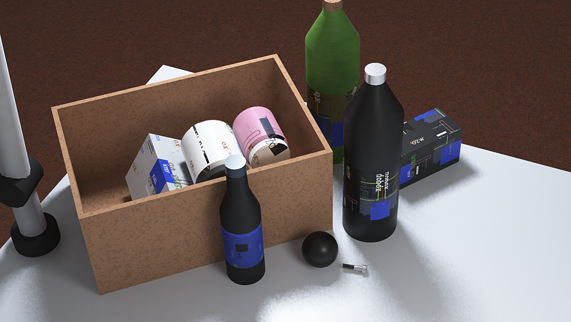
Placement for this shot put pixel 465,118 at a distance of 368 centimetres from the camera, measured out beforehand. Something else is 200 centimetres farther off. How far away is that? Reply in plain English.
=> Going by the figure you gave, it's 568 centimetres.
